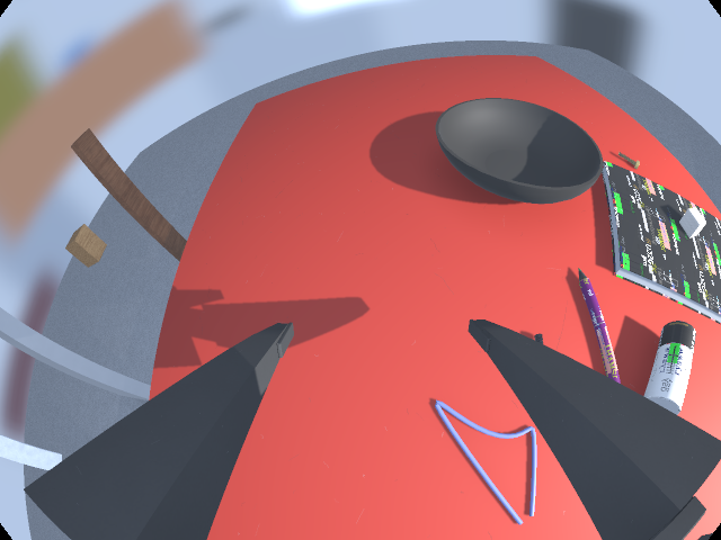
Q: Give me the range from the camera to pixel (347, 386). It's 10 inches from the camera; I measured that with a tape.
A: 10 inches
